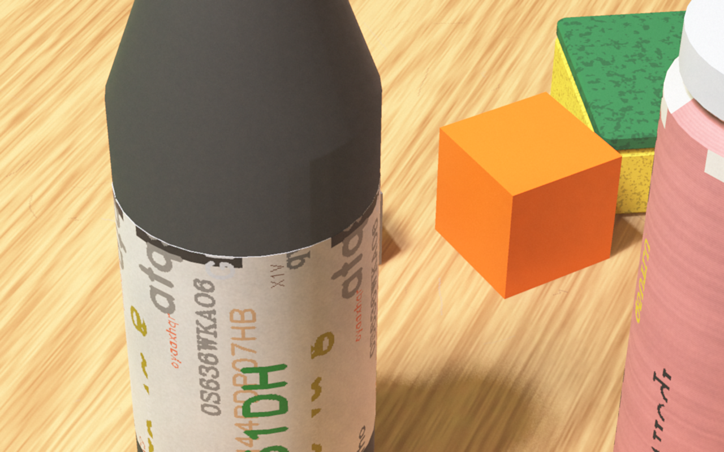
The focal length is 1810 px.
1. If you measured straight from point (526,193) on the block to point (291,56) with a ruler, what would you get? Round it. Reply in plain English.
Around 7 inches.
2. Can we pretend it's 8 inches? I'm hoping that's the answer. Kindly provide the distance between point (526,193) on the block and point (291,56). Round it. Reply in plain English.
Estimated: 7 inches.
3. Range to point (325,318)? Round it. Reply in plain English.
Close to 16 inches.
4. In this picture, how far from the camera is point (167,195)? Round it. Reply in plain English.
15 inches or so.
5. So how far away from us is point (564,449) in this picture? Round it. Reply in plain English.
20 inches.
